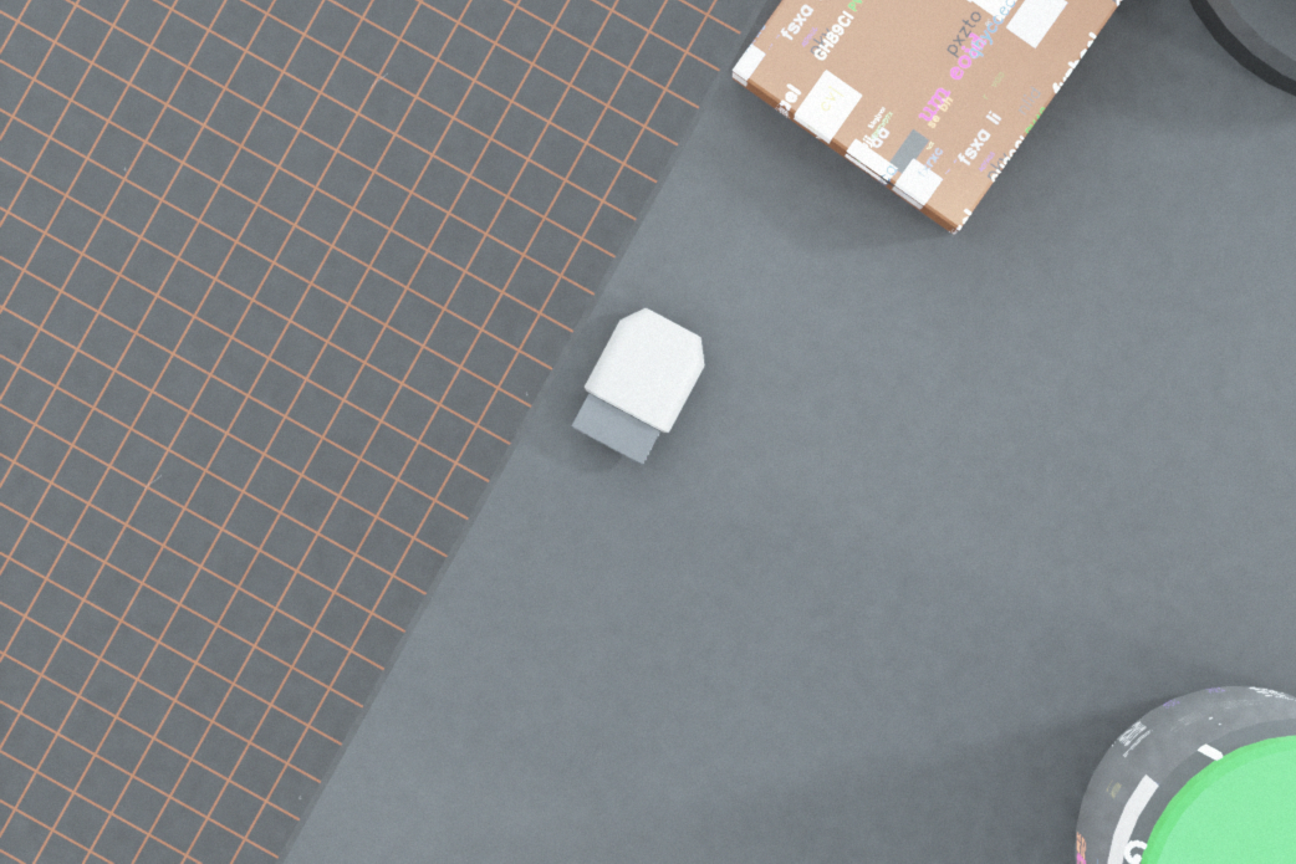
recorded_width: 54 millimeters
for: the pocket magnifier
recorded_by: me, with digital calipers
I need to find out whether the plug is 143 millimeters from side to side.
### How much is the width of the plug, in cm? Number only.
2.5

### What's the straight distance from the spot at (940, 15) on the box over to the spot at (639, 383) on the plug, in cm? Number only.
12.4

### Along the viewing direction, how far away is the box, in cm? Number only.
100.3

